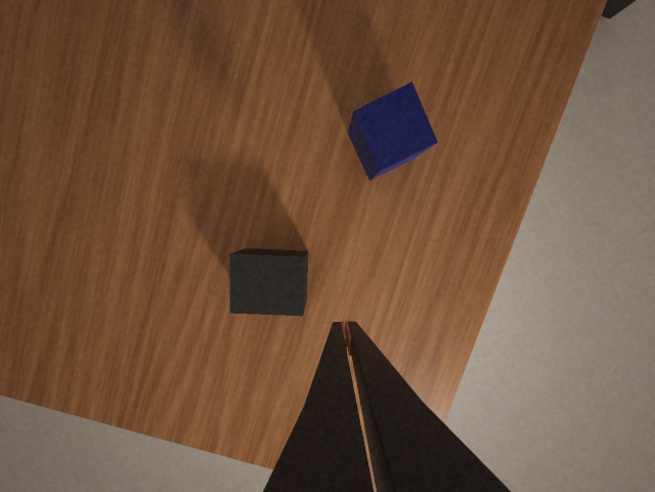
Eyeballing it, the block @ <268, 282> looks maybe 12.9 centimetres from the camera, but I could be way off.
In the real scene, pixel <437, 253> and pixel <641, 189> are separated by 154 centimetres, point to point.
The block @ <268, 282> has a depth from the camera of 16.3 centimetres.
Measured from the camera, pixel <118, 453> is 118.2 centimetres away.
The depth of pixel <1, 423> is 116.3 centimetres.
